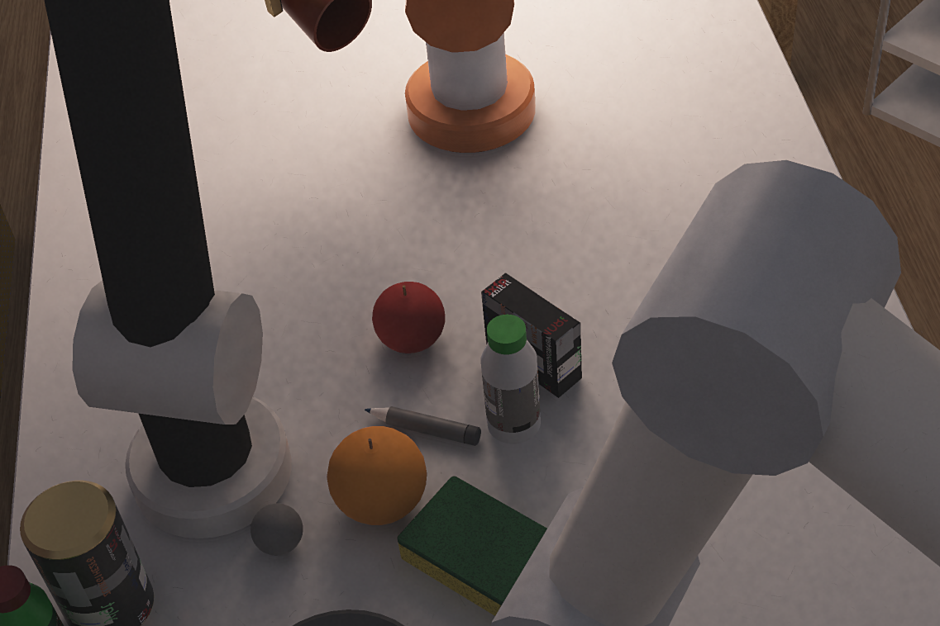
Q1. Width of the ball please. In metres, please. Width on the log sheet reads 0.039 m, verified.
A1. 0.039 m

